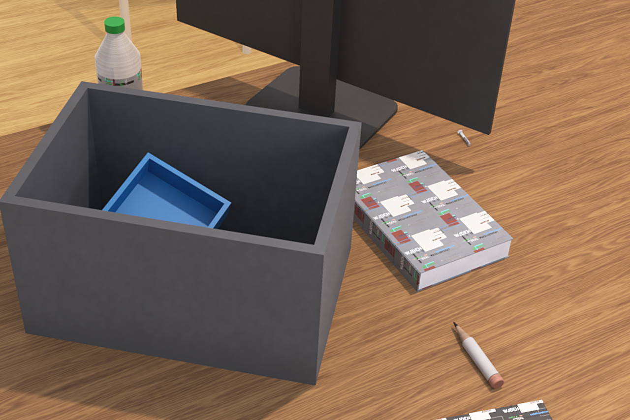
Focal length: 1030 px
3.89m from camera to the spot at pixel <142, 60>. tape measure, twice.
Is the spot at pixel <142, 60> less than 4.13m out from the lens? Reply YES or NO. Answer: YES
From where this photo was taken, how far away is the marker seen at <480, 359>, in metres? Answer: 1.54m
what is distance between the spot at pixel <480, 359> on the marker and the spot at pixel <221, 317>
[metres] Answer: 0.4m
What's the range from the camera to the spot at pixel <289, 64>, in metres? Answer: 2.18m
